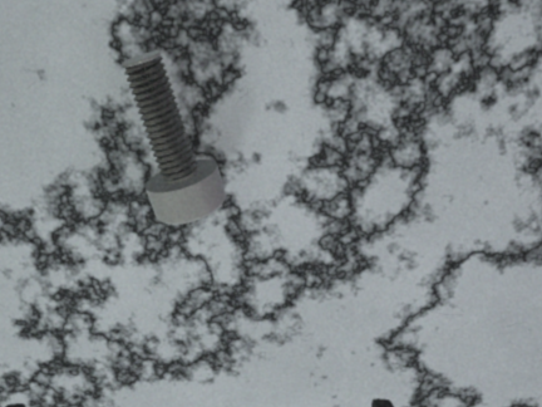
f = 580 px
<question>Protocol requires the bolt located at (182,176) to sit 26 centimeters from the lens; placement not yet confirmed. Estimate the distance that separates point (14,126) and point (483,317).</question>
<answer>About 23.1 centimeters.</answer>
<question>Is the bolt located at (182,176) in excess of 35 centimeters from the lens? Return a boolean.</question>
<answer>False</answer>
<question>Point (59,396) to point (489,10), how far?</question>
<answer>About 27 centimeters.</answer>
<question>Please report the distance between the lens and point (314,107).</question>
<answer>About 24 centimeters.</answer>
